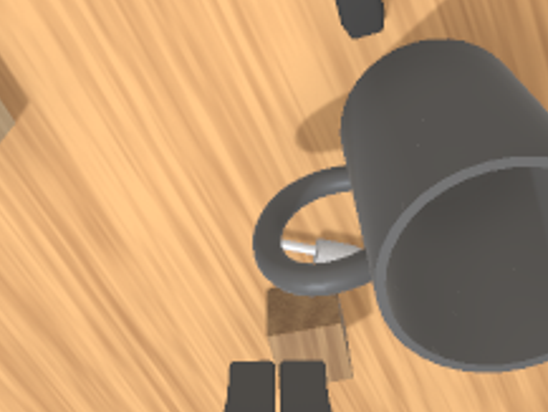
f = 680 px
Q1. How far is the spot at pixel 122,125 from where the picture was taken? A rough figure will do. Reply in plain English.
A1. 0.27 meters from the camera.

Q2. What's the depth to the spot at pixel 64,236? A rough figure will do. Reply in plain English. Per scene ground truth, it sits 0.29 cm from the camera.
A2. That 0.29 cm doesn't fit this picture. I'd estimate 0.29 meters.

